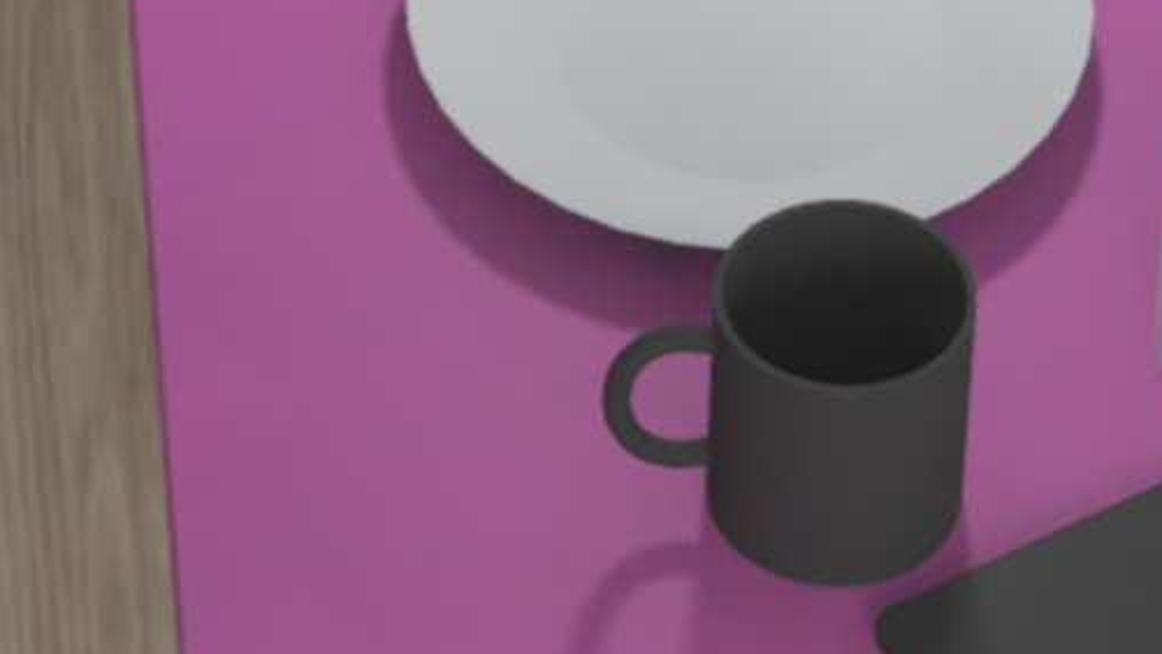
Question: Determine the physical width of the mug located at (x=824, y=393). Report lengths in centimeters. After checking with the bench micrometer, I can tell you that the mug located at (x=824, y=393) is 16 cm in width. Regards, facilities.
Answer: 16 cm

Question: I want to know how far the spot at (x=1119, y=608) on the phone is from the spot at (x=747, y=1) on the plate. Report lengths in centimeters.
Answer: I get 40 cm.

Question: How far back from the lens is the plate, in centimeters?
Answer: That's 386 cm.

